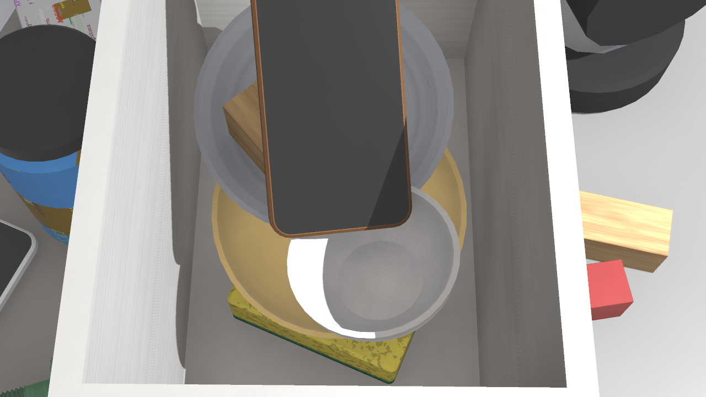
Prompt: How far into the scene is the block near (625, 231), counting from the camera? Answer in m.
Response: I'd say 0.574 metres.

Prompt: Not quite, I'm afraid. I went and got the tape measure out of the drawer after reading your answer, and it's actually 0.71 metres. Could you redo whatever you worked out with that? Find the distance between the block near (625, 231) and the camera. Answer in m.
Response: The answer is 0.71 metres.

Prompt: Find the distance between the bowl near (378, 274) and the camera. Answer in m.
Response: The depth is 0.598 metres.

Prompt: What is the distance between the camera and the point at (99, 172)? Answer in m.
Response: That's 0.467 metres.

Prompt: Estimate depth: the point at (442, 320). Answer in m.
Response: The camera is 0.717 metres from the point at (442, 320).

